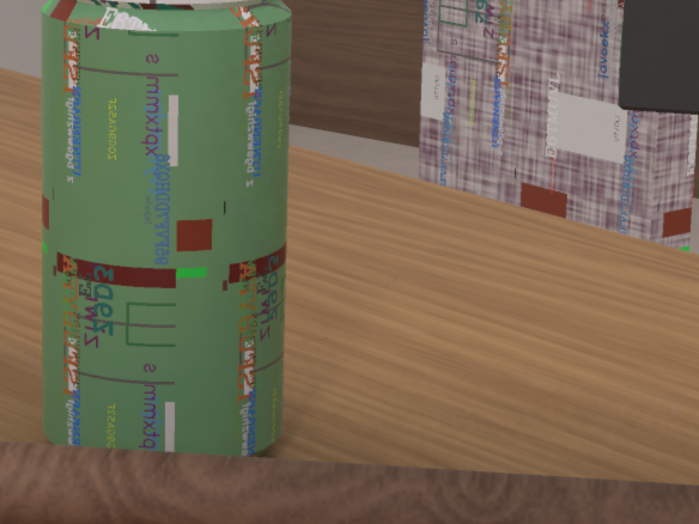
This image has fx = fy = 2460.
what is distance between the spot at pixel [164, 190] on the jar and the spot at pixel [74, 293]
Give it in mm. 42 mm
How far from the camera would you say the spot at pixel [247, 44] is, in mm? 673 mm
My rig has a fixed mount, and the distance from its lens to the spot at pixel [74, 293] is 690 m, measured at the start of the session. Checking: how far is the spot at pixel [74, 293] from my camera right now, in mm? About 690 mm, going by the photo. Is 690 m a typo?
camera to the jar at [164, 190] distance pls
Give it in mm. 674 mm
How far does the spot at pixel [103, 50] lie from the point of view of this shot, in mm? 667 mm
